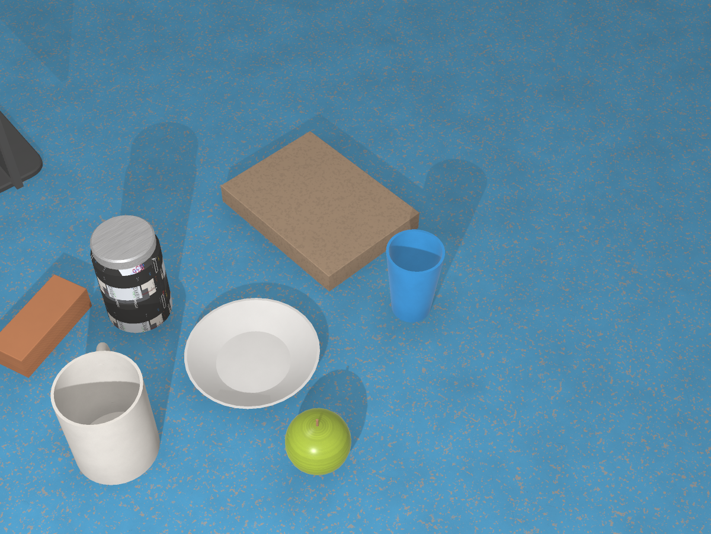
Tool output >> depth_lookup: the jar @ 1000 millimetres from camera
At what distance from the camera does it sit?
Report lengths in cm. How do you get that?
Depth ≈ 100.0 cm, as given
There's nothing to calculate: the depth is 100.0 cm.
